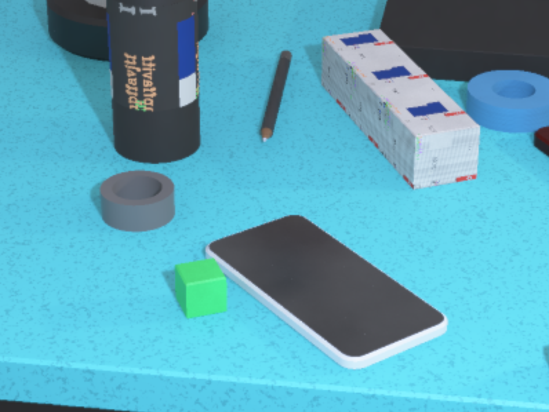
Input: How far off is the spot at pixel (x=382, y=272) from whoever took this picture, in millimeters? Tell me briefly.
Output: It's 945 millimetres away.
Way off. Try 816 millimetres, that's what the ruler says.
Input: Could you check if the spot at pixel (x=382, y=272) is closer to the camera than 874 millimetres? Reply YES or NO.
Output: YES
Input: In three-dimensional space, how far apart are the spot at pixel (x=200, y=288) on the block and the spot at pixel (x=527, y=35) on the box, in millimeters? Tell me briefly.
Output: 368 millimetres
